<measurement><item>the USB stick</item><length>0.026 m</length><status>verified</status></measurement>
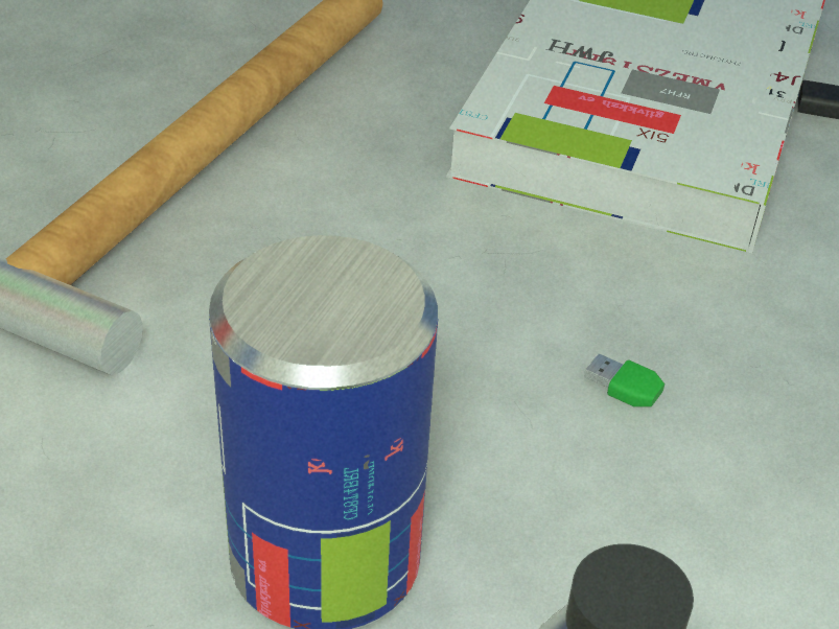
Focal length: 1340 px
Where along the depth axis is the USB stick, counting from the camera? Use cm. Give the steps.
Real size = 2.6 cm (as stated)
Edges: (590, 364), (658, 395)
Size in the image = √((658 − 590)² + (395 − 364)²) = 75 px
Depth = focal length × real size / size in the image = 1340 × 2.6 / 75 = 46.5 cm
